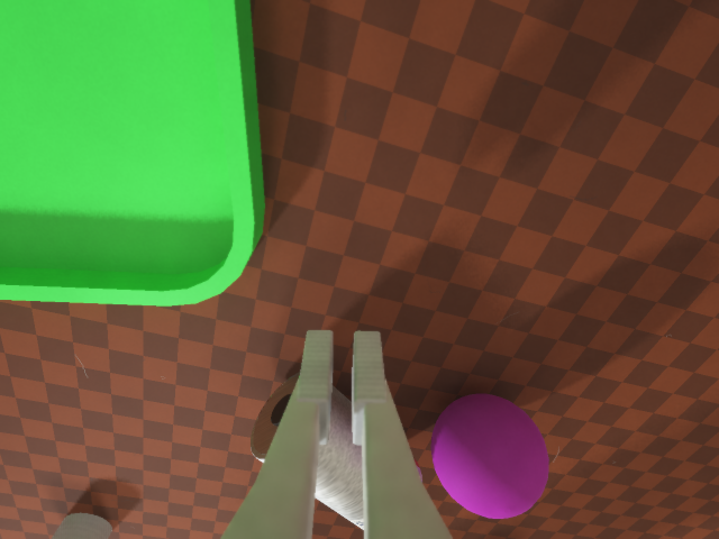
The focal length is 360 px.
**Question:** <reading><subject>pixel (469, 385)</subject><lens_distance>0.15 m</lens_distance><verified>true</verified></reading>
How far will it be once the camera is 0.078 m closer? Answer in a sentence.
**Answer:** Going by the figure you gave, it's 0.072 m.

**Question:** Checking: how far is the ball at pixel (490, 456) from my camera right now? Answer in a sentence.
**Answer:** It's 0.119 m away.

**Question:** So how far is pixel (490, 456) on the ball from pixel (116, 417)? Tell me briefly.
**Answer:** 0.154 m

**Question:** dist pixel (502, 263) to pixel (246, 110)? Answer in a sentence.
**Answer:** It comes to 0.091 m.

